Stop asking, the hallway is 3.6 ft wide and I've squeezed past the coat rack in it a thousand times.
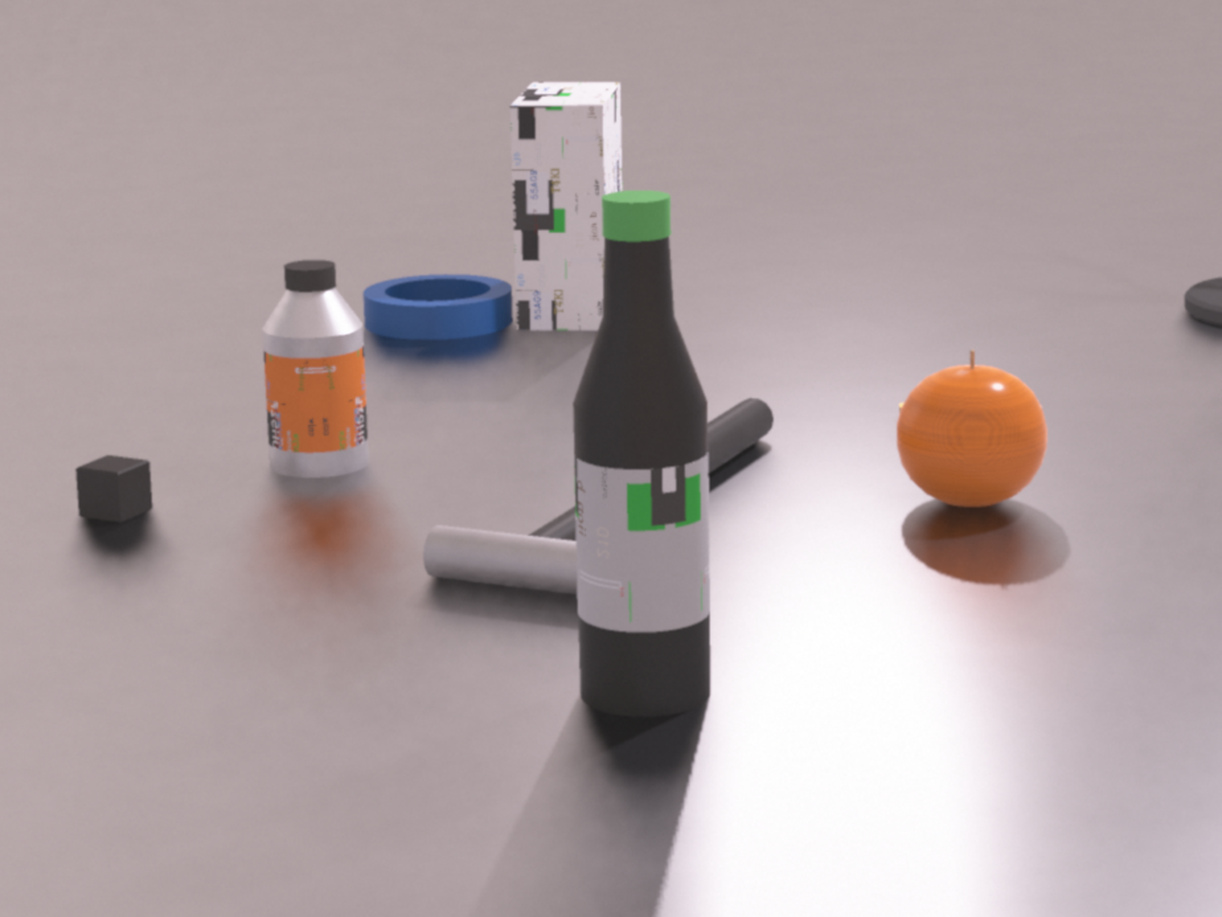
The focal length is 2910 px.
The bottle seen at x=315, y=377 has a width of 0.2 ft.
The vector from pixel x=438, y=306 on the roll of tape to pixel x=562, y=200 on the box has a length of 0.4 ft.
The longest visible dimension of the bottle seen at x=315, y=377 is 0.4 ft.
